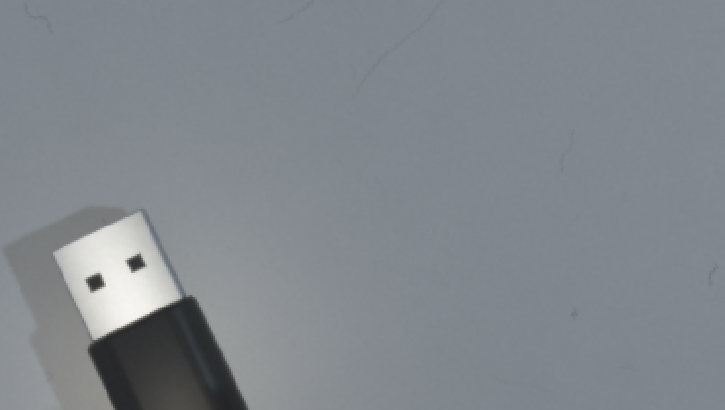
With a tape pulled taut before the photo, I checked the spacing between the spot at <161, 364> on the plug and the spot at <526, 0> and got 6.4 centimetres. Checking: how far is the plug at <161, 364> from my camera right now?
It's 15.3 centimetres away.
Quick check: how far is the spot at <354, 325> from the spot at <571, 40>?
Straight line: 4.5 centimetres.
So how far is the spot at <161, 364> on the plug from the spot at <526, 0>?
The stated value is 6.4 centimetres.
